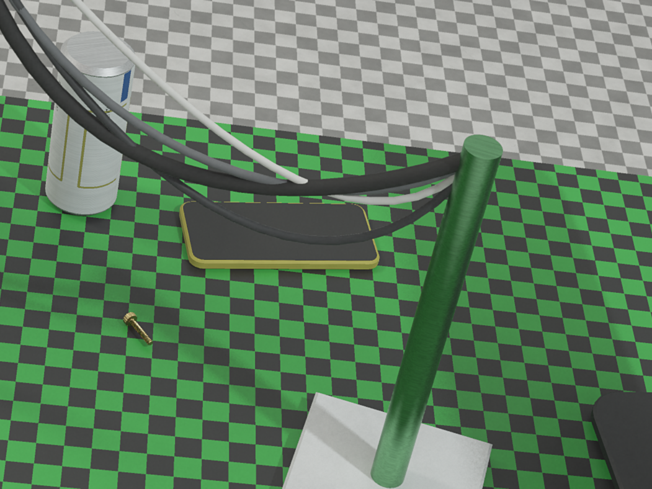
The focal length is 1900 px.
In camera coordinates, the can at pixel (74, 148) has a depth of 1366 millimeters.
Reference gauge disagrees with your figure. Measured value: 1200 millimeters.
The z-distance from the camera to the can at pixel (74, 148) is 1200 millimeters.
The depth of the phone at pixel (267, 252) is 1232 millimeters.
